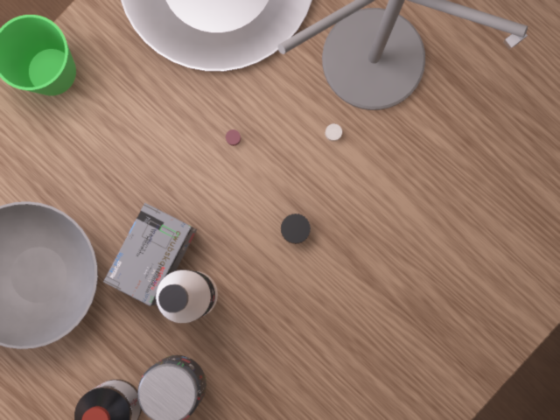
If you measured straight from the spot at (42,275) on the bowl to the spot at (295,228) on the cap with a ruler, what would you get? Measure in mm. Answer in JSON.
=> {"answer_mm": 331}
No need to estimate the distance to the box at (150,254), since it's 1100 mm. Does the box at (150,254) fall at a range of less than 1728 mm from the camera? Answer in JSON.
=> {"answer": true}
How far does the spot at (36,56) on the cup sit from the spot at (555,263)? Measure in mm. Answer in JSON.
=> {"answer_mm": 701}
